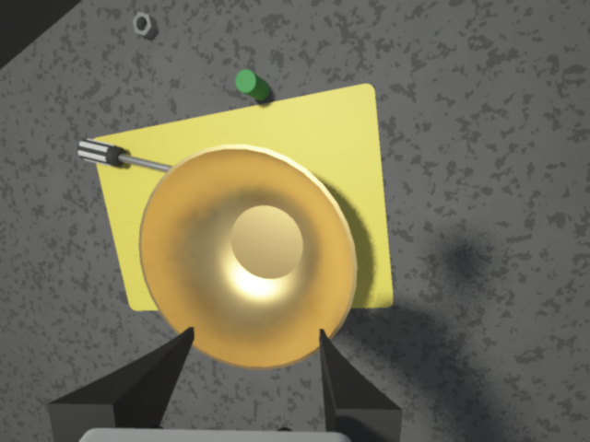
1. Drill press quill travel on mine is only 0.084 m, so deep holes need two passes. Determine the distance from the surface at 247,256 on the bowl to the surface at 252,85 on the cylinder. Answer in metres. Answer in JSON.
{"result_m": 0.168}
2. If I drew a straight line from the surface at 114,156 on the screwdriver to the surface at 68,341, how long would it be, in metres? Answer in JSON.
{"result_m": 0.285}
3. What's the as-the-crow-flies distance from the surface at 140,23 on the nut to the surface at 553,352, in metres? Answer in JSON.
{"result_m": 0.501}
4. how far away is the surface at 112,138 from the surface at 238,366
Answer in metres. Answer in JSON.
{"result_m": 0.28}
